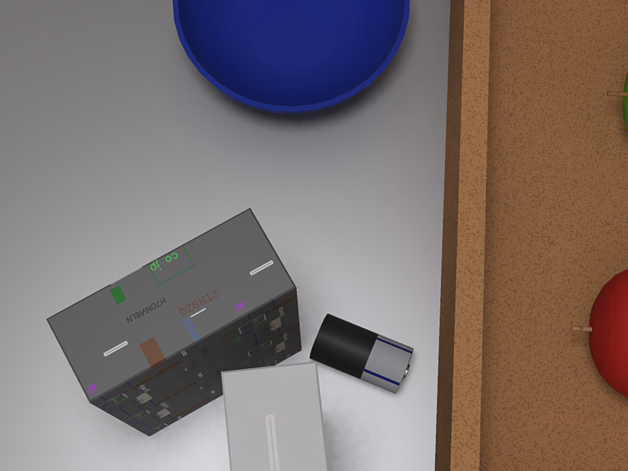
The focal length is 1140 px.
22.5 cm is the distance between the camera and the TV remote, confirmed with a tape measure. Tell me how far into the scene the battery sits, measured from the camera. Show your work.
Physical span ≈ 5.1 cm
Opposite edges: (316, 334), (407, 372)
Span in the image = √((407 - 316)² + (372 - 334)²) = 99 px
Depth = focal length × physical span / span in the image = 1140 × 5.1 / 99 = 58.7 cm
